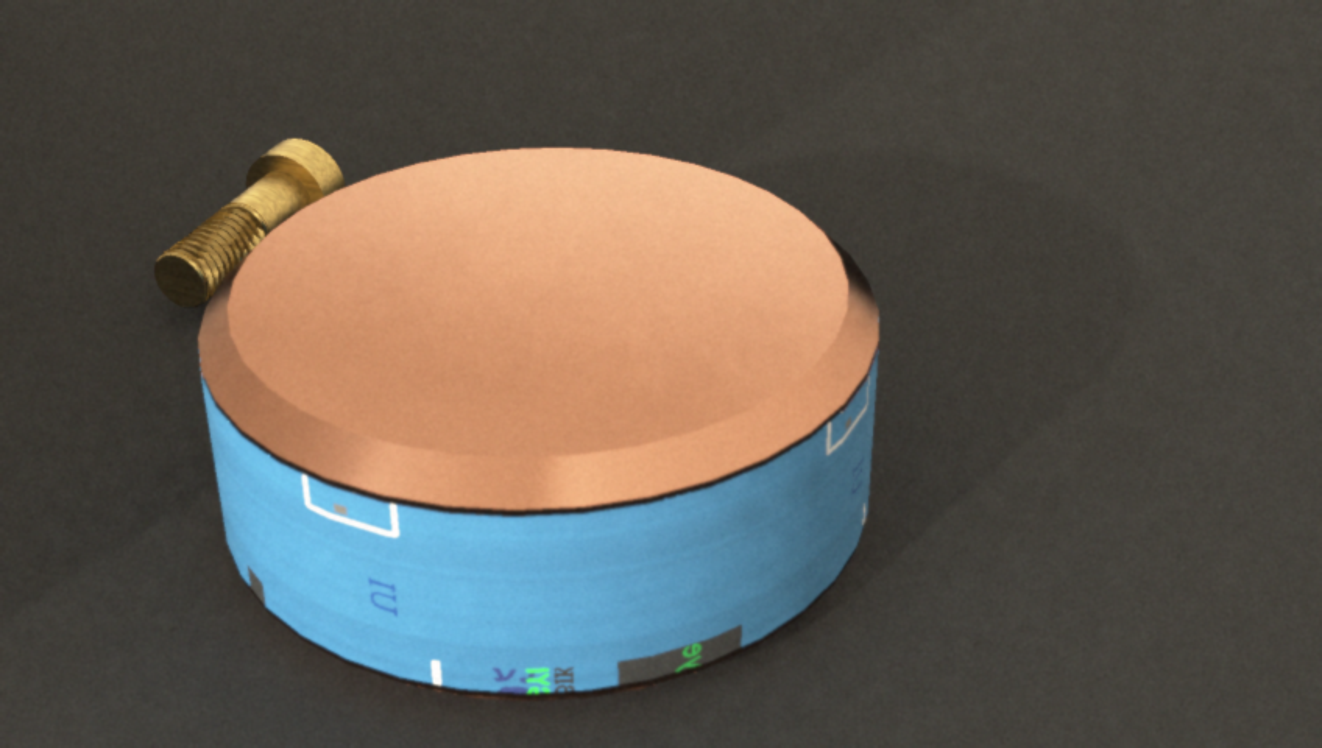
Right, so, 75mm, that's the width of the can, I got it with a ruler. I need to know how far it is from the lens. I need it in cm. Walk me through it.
True size ≈ 7.5 cm (as stated)
Edge pixels: (209, 424), (872, 424)
Size in pixels = 872 − 209 = 663 px
Focal length ≈ 1910 px
Depth = focal length × true size ÷ size in pixels = 1910 × 7.5 ÷ 663 = 21.6 cm
